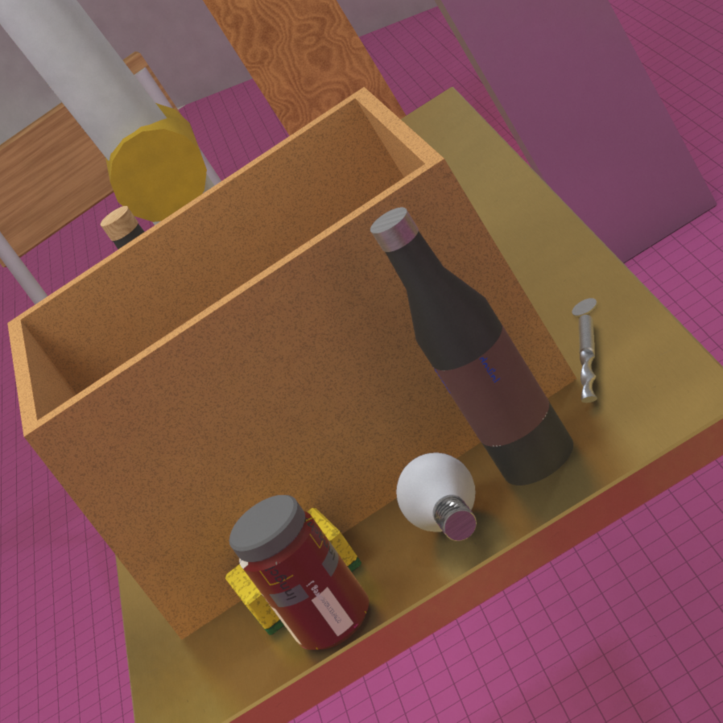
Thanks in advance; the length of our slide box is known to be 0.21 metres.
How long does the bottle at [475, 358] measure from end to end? 0.24 metres
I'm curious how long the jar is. 0.12 metres
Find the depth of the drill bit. 1.42 metres
